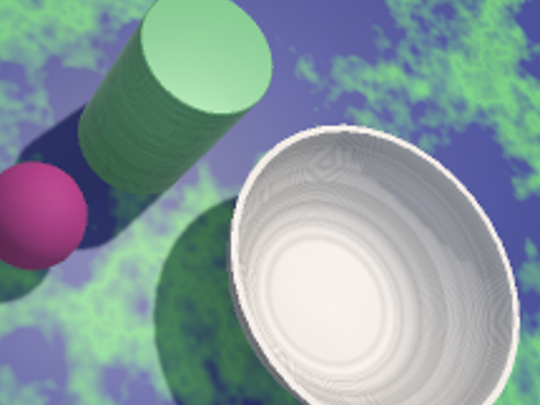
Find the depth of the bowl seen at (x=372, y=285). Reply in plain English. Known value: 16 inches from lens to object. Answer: The distance between the lens and the bowl seen at (x=372, y=285) is 16 inches.
